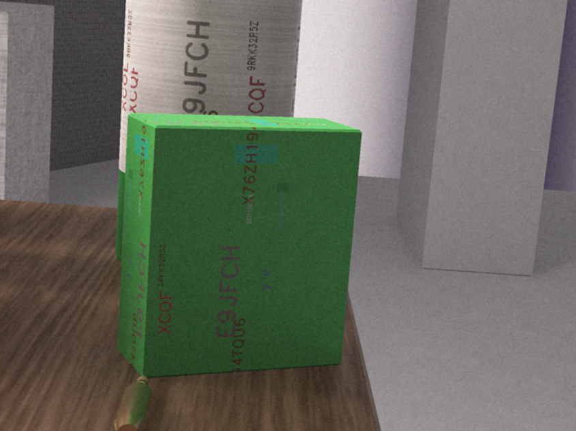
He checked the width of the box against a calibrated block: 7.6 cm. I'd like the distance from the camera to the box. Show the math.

Physical size ≈ 7.6 cm (given)
Edges: (122, 243), (351, 253)
Apparent size = √((351 - 122)² + (253 - 243)²) = 229 px
Focal length ≈ 1210 px
Distance from the camera = focal length · physical size / apparent size = 1210 · 7.6 / 229 = 40.2 cm
